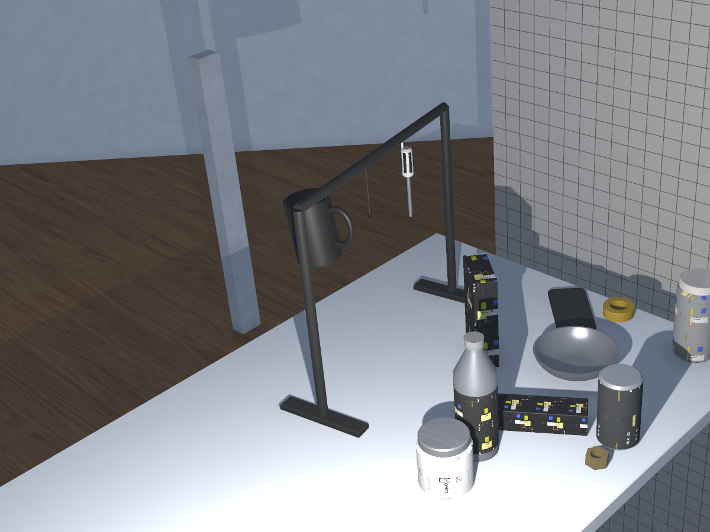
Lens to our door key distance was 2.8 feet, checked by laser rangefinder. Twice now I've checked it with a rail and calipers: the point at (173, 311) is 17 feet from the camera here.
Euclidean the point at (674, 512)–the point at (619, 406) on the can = 4.4 feet
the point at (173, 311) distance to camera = 17 feet
